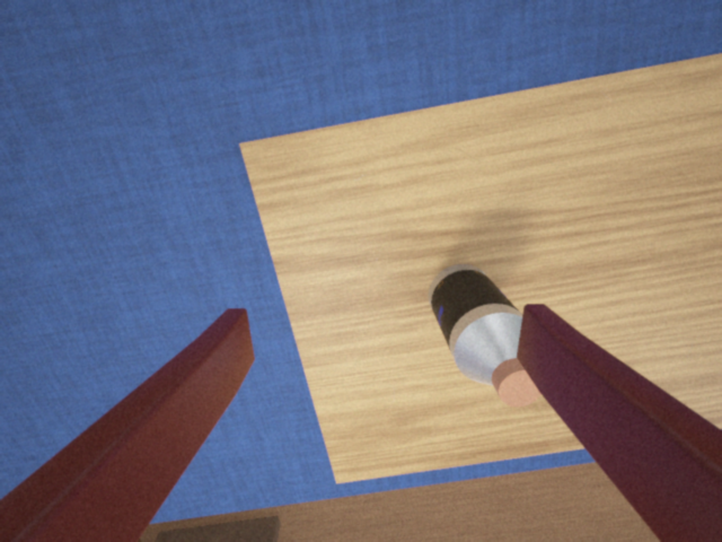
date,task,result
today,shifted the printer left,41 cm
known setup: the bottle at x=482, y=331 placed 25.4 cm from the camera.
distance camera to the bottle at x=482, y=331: 25.4 cm
